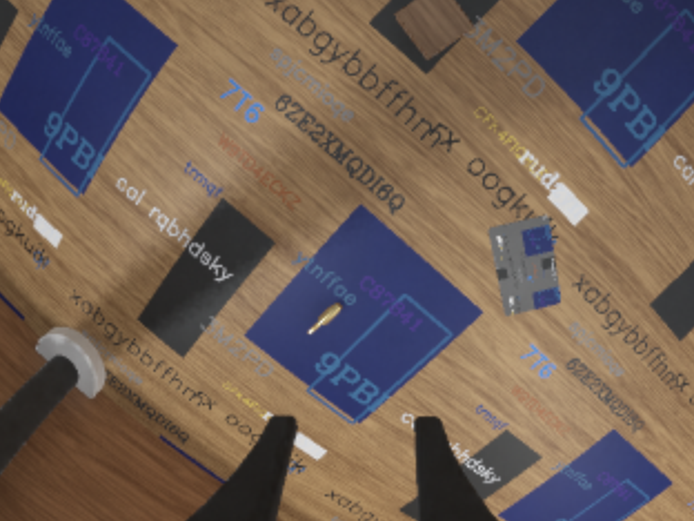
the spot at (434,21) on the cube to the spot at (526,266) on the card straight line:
222 mm
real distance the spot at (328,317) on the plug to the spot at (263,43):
243 mm
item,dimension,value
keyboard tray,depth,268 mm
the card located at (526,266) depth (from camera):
430 mm
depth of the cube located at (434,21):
335 mm
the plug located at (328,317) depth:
459 mm
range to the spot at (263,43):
394 mm
